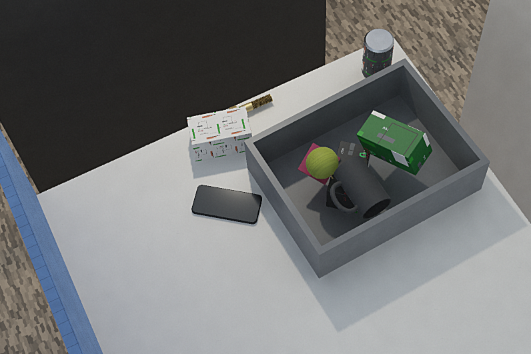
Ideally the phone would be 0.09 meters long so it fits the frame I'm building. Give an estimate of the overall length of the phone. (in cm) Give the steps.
Distance from the camera ≈ 202.6 cm
Opposite edges: (194, 198), (259, 210)
Apparent size = sqrt((259 - 194)^2 + (210 - 198)^2) = 66 px
Focal length ≈ 940 px
Physical size = distance from the camera * apparent size / focal length = 202.6 * 66 / 940 = 14.2 cm
